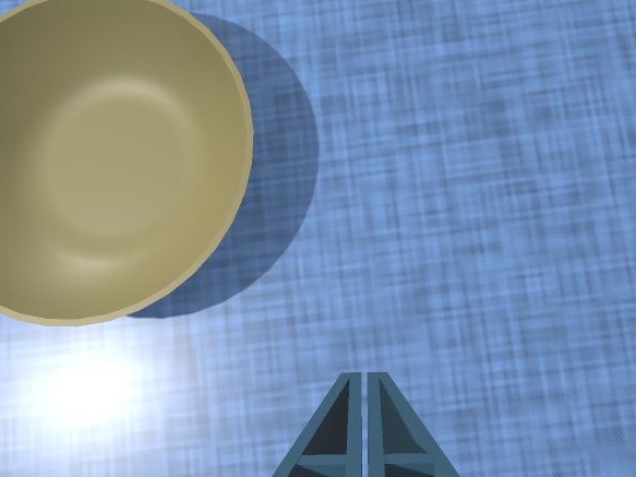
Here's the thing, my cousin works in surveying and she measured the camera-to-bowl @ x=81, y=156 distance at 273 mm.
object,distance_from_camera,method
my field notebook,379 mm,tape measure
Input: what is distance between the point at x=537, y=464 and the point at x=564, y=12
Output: around 193 mm
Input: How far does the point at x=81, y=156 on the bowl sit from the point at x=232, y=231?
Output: around 77 mm
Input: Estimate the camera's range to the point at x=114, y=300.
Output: around 239 mm
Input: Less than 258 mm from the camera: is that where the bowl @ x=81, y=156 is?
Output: no
